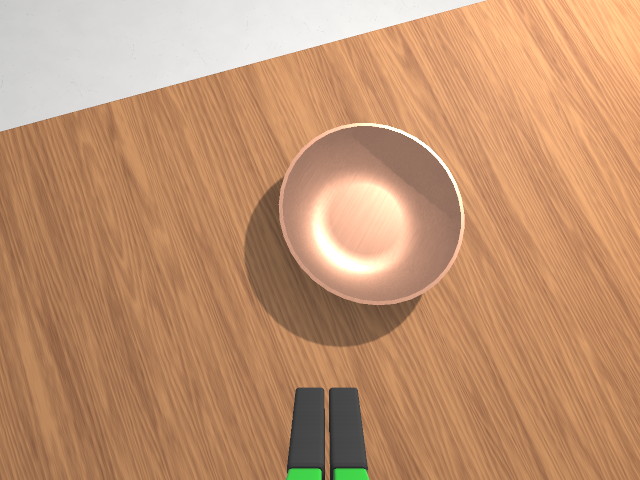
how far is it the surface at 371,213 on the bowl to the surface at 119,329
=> 22.6 centimetres.
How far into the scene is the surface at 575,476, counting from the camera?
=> 32.6 centimetres.
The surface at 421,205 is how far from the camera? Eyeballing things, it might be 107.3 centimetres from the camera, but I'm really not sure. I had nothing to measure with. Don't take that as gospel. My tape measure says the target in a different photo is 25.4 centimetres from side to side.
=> 35.5 centimetres.
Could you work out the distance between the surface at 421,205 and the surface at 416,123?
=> 8.8 centimetres.
